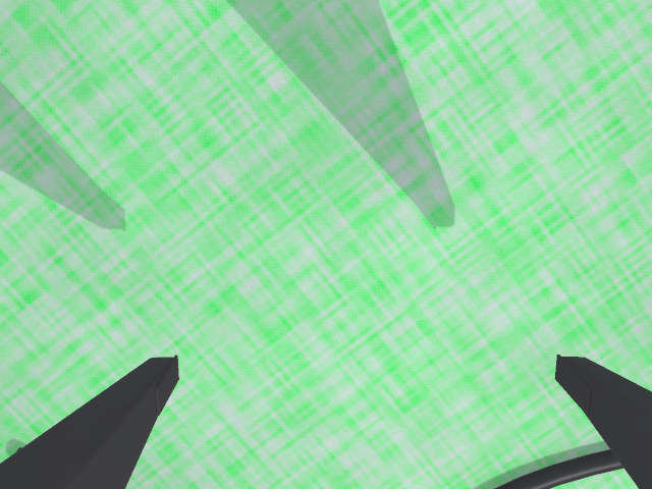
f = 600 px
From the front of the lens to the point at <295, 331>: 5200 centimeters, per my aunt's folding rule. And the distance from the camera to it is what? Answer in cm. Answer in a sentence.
Roughly 18.8 centimeters. The 5200 centimeters figure must have the wrong number or unit.
